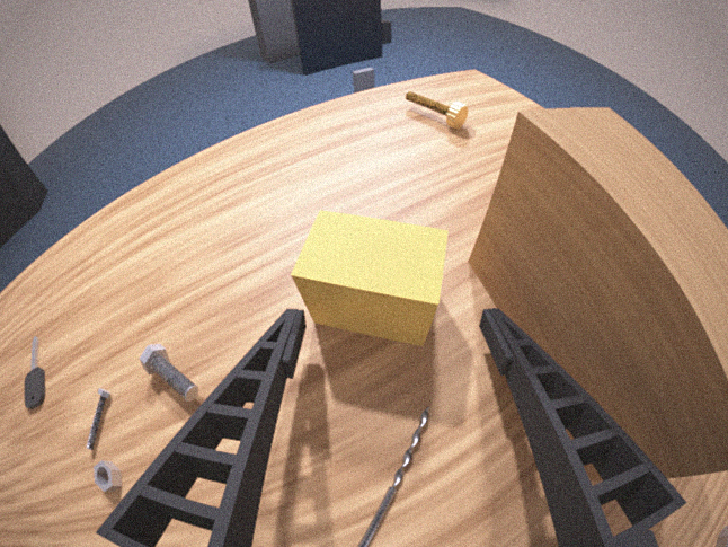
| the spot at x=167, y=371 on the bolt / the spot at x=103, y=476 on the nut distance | 68 millimeters. |
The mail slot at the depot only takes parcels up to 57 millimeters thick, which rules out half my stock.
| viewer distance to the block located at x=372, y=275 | 91 millimeters. |
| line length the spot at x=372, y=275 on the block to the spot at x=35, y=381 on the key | 212 millimeters. |
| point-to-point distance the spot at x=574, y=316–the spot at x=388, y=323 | 61 millimeters. |
